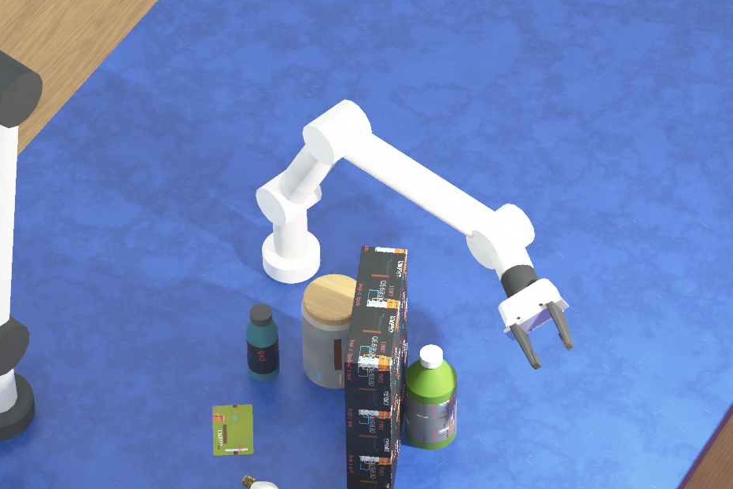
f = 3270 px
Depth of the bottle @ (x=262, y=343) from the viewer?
4.4 meters
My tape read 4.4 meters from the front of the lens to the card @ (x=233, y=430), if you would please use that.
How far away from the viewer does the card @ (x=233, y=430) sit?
4.4 meters
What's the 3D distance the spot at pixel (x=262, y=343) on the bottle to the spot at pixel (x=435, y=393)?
0.26 meters
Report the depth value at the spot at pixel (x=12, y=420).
4.37 meters
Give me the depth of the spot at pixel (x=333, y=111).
4.29 meters
